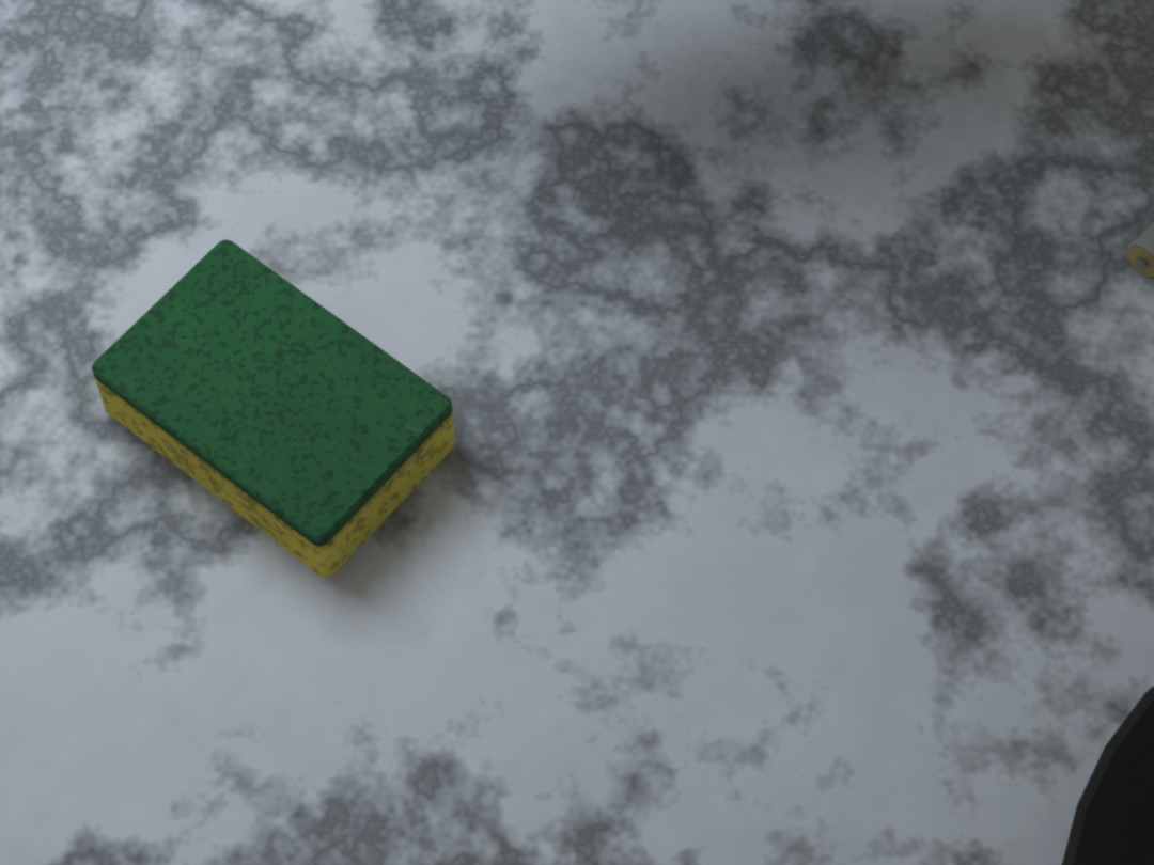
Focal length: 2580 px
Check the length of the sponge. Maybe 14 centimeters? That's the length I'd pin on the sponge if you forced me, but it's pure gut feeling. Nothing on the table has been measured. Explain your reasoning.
Depth ≈ 84.1 cm
Edges: (150, 308), (402, 500)
Apparent span = √((402 − 150)² + (500 − 308)²) = 317 px
Real span = depth × apparent span ÷ focal length = 84.1 × 317 ÷ 2580 = 10.3 cm
